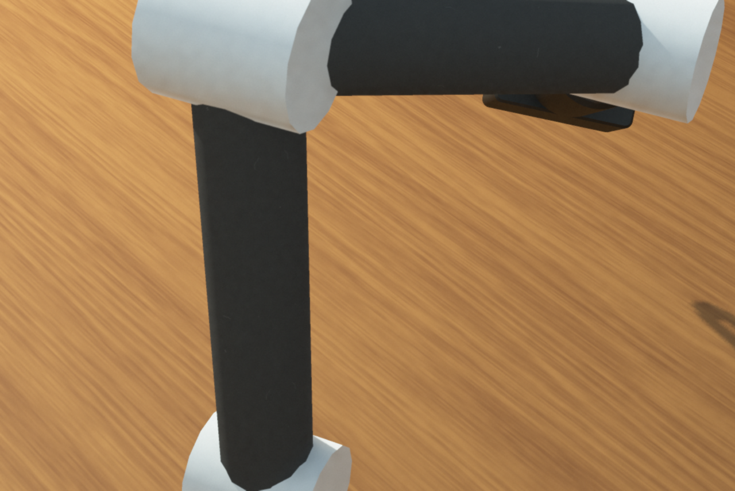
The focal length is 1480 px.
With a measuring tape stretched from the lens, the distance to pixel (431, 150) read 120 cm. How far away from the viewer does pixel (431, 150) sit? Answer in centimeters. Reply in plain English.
The depth is 120 cm.

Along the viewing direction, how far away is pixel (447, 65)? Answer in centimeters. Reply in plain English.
It's 64.2 cm away.

